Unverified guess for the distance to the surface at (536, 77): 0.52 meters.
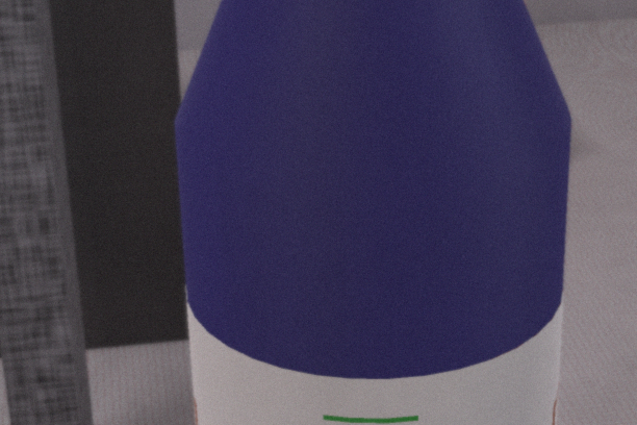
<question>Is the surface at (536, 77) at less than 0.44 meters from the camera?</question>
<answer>Yep.</answer>
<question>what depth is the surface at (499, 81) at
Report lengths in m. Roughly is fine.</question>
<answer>0.26</answer>
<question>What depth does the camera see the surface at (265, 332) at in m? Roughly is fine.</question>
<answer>0.27</answer>
